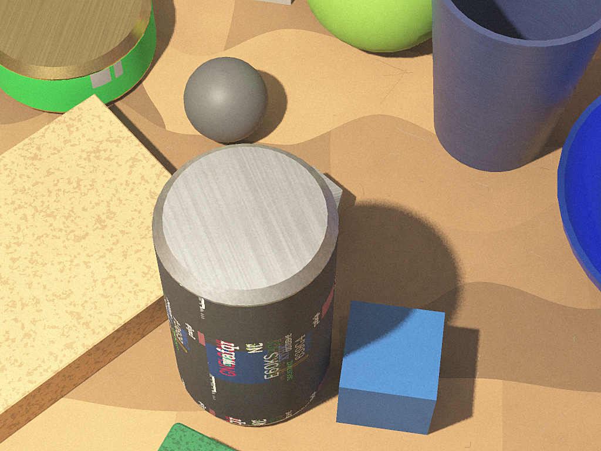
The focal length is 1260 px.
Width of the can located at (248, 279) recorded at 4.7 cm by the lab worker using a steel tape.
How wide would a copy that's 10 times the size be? 47 cm.
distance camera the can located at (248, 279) About 32.1 cm.
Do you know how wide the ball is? About 2.9 cm.
